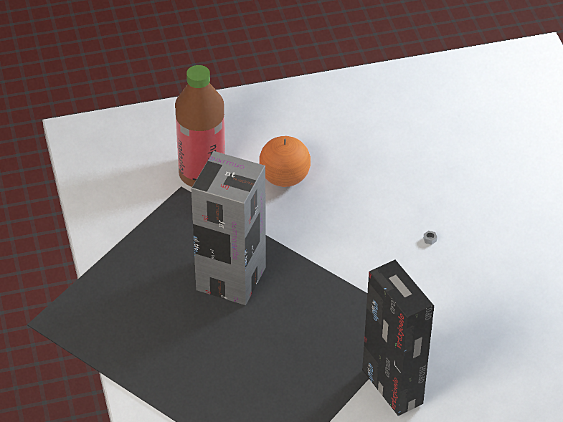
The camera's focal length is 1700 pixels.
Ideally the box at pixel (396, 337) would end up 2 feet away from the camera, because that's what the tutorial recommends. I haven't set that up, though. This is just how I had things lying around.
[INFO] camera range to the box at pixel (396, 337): 6 feet.
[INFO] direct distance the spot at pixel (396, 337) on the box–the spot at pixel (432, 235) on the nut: 1 foot.
